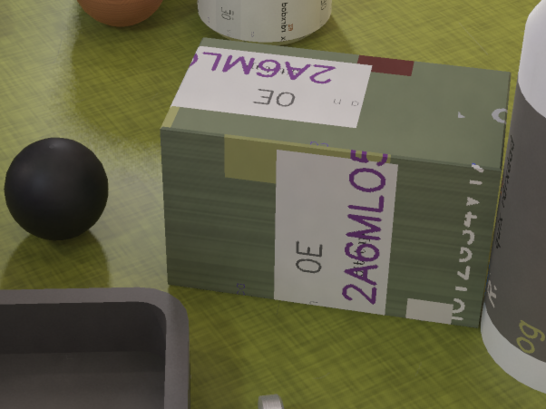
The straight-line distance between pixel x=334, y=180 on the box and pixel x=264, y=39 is 0.204 meters.
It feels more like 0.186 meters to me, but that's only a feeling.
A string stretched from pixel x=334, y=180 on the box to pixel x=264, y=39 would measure 0.204 meters.
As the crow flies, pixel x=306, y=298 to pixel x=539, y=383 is 0.096 meters.
